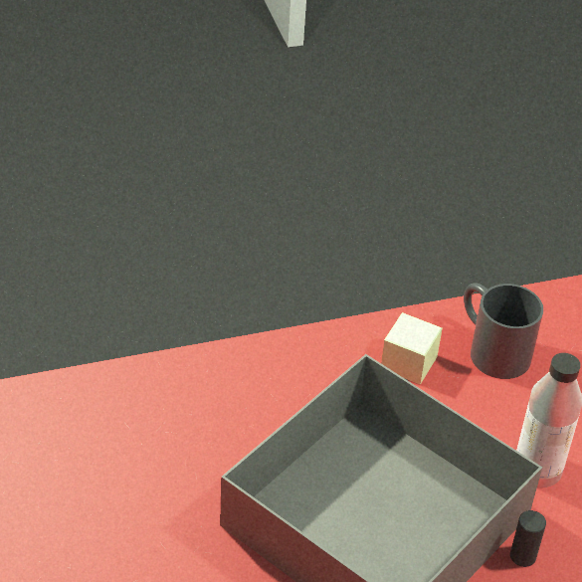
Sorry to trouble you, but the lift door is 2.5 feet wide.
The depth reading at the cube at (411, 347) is 5 feet.
